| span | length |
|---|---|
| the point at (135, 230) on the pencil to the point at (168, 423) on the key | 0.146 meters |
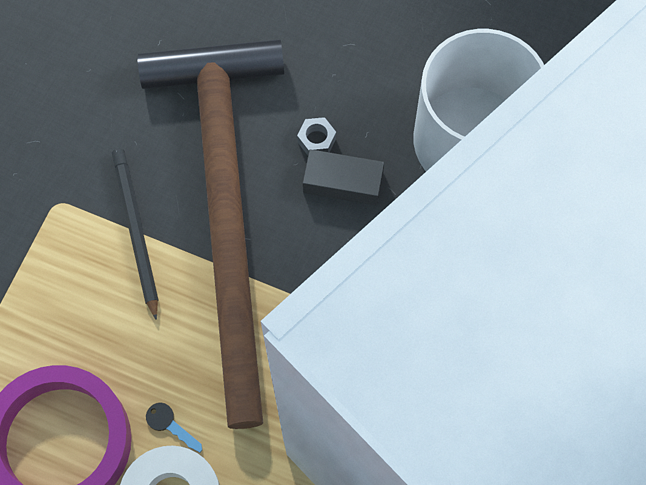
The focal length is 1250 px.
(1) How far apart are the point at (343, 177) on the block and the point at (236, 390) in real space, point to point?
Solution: I get 0.18 meters.
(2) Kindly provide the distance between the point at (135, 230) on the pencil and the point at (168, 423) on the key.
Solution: 0.146 meters, going by the figure you gave.
